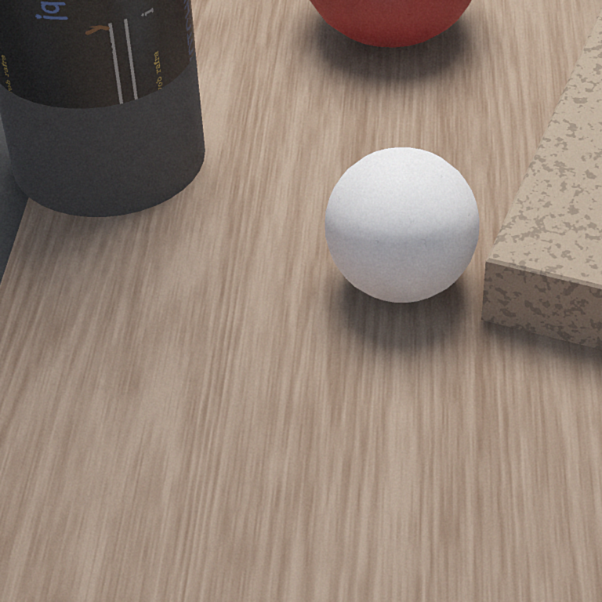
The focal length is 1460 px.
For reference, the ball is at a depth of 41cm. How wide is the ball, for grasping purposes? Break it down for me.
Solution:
Distance = 41.0 cm (your figure)
Edges: (325, 224), (479, 224)
Apparent span = 479 - 325 = 154 px
True span = distance × apparent span / focal length = 41.0 × 154 / 1460 = 4.3 cm
